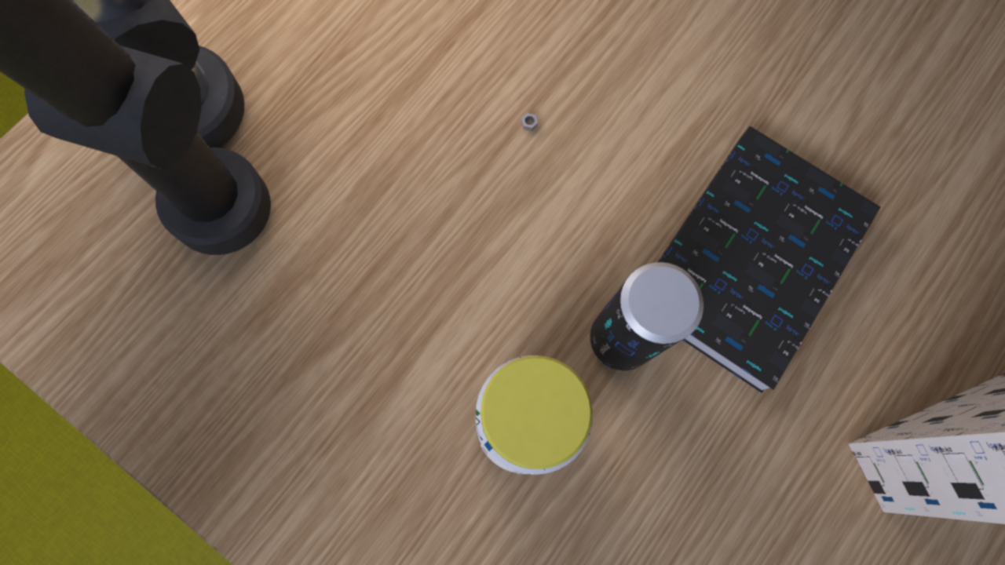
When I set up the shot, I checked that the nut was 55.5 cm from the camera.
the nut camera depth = 55.5 cm
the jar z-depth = 39.6 cm
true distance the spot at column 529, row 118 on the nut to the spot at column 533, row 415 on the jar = 25.7 cm
